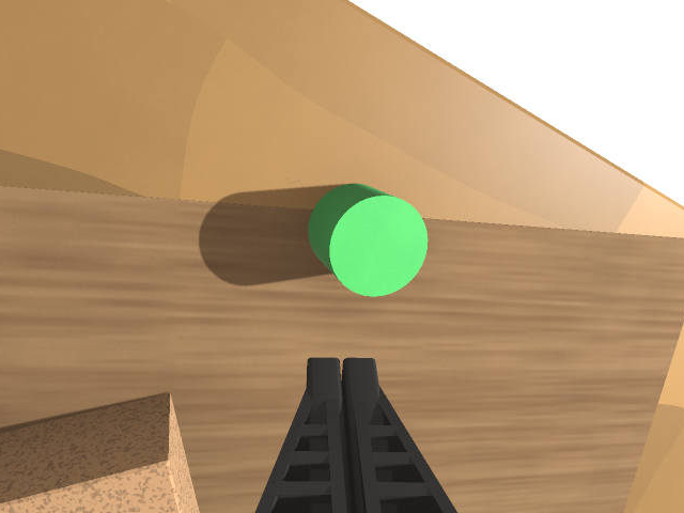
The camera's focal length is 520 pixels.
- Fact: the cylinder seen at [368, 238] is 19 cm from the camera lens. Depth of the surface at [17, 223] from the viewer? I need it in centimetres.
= 18.2
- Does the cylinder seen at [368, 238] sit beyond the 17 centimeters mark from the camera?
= yes
